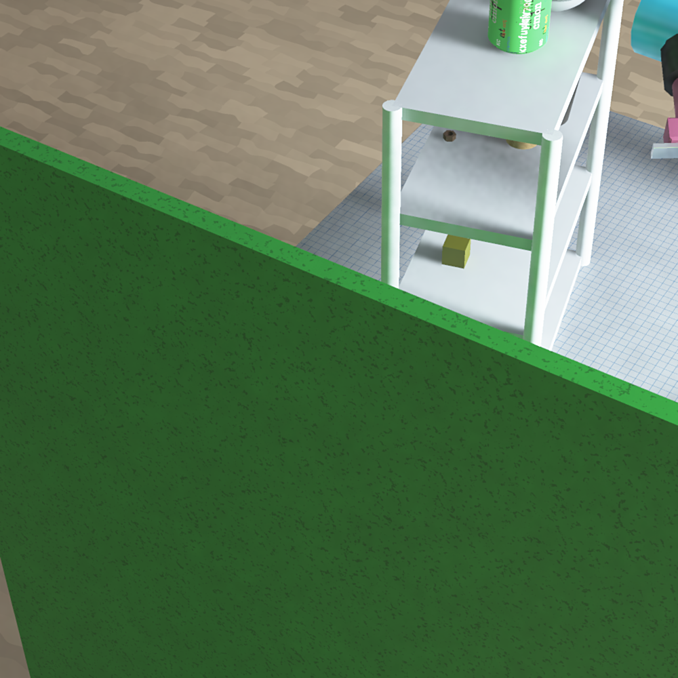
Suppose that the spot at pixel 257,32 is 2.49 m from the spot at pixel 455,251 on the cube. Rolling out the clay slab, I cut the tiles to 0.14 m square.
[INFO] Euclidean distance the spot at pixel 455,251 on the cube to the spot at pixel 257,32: 2.49 m
